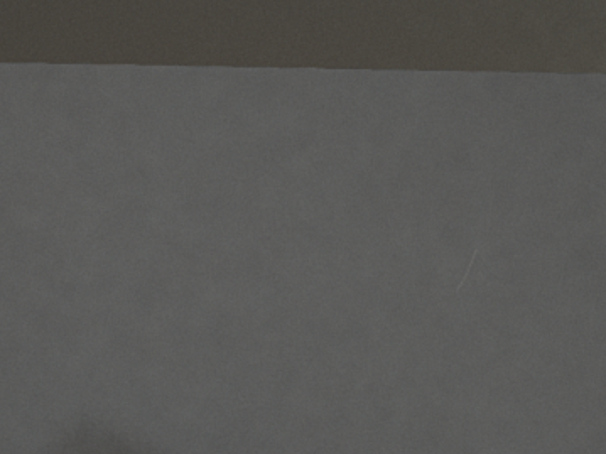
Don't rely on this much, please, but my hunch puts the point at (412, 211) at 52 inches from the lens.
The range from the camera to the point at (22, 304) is 5.7 inches.
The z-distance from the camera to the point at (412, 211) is 8.5 inches.
